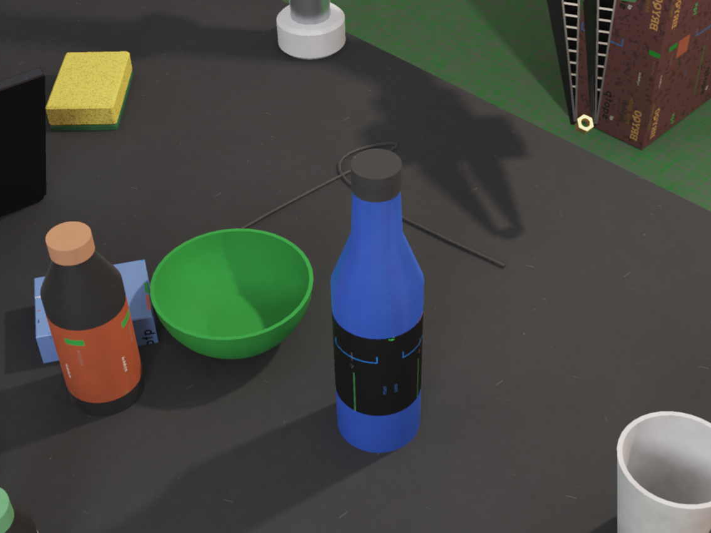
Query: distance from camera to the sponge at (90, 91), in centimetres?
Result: I'd say 107.4 cm.
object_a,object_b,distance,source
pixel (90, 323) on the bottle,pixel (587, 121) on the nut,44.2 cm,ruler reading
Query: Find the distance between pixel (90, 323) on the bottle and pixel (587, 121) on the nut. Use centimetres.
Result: 44.2 cm
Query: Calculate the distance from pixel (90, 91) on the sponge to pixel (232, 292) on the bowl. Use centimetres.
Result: Straight line: 32.2 cm.
